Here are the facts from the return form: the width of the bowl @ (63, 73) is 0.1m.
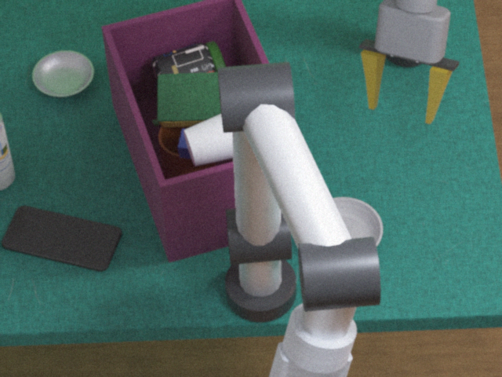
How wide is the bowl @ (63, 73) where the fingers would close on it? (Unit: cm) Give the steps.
Actual size = 10.0 cm (from the question)
Answer: 10.0 cm
